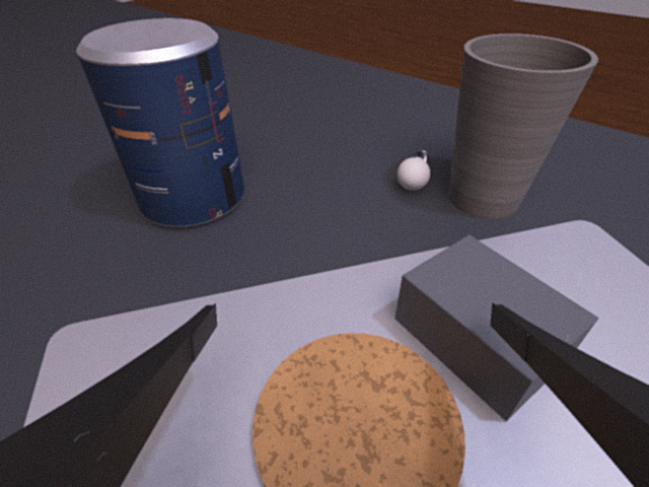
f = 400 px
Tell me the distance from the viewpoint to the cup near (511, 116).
21.5 centimetres
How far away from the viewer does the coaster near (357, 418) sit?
16.6 centimetres
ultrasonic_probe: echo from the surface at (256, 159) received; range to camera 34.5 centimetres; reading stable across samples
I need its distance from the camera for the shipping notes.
34.5 centimetres
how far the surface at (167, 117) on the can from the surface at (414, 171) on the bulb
16.8 centimetres
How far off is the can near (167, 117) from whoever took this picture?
22.2 centimetres
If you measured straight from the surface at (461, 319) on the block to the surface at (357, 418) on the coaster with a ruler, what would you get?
6.2 centimetres
